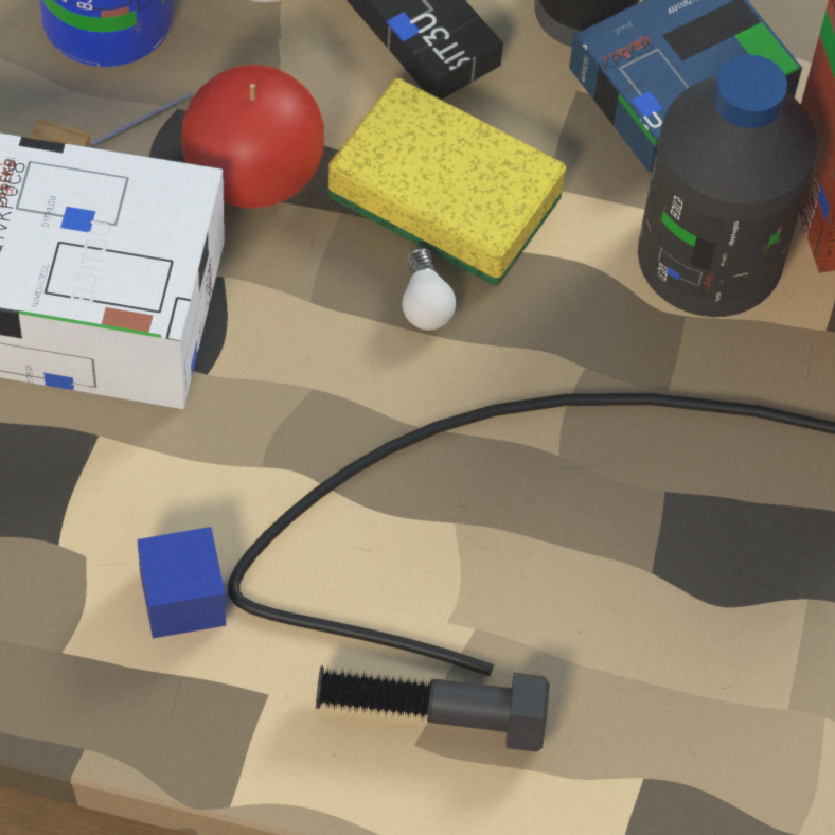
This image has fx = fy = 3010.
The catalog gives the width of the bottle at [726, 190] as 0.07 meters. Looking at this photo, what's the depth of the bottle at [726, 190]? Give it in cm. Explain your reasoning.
Physical span = 7.0 cm (from the question)
Opposite edges: (652, 166), (801, 203)
Span in the image = √((801 − 652)² + (203 − 166)²) = 154 px
Depth = focal length × physical span / span in the image = 3010 × 7.0 / 154 = 136.8 cm
